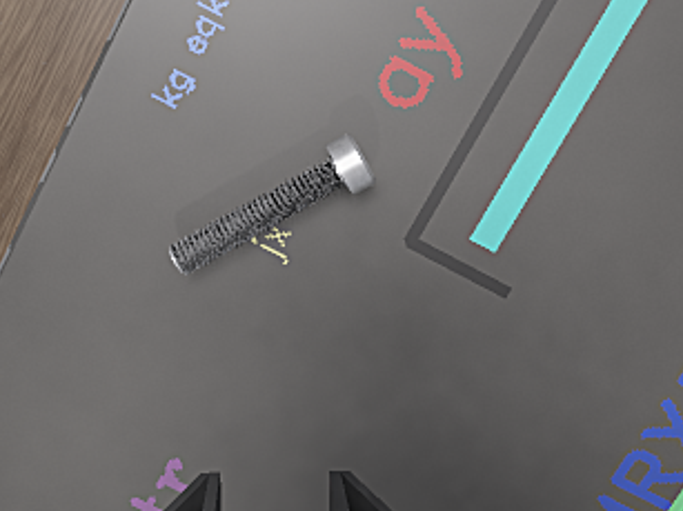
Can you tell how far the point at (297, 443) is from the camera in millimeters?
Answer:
Approx. 255 millimeters
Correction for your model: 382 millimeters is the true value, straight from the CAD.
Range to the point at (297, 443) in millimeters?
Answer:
382 millimeters
